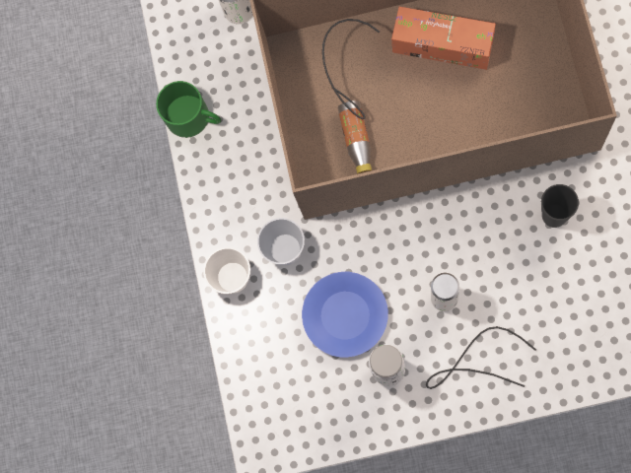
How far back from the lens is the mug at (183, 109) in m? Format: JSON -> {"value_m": 2.59}
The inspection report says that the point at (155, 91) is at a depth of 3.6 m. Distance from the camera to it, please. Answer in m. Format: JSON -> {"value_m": 3.6}
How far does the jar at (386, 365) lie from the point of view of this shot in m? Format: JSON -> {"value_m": 2.49}
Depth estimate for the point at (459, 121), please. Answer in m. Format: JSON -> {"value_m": 2.74}
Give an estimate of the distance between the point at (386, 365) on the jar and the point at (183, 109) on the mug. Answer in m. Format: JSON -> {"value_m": 0.75}
